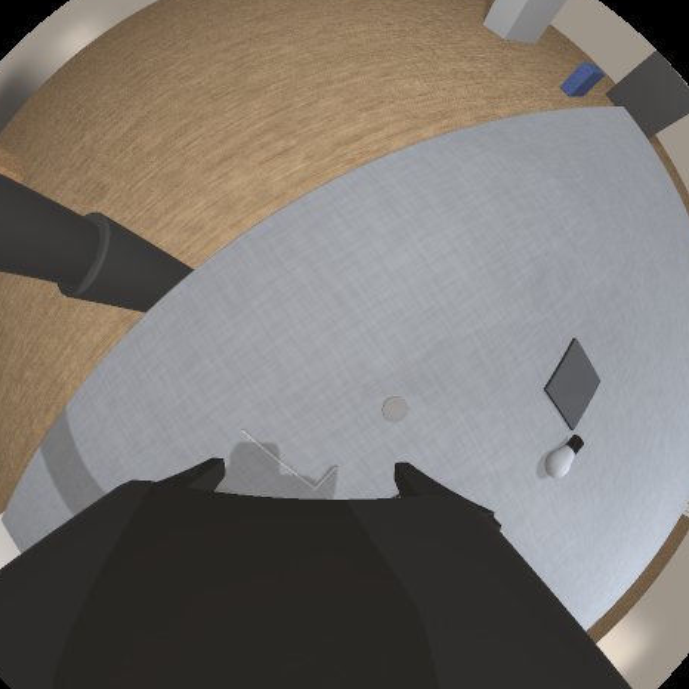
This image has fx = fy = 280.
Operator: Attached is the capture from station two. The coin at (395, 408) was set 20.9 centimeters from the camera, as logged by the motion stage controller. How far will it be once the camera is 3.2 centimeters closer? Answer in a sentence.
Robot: That comes to 17.7 centimeters.
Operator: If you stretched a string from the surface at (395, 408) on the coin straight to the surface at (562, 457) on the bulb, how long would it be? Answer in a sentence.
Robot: I get 17.6 centimeters.
